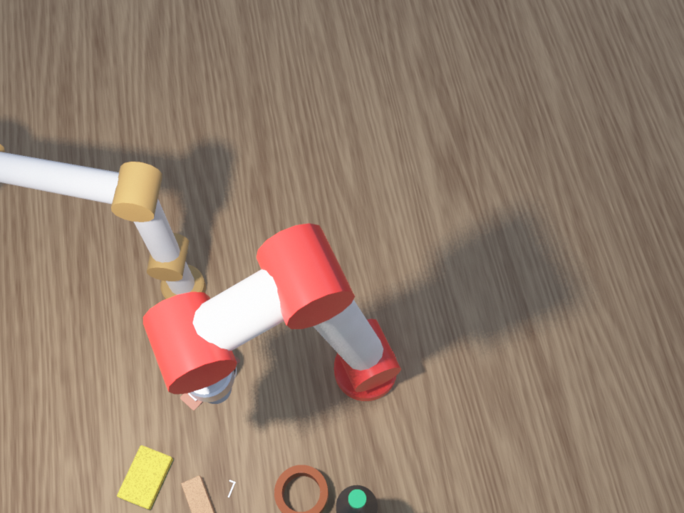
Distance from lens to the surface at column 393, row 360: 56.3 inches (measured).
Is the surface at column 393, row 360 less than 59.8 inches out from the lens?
yes

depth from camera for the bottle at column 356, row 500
That's 47.3 inches.

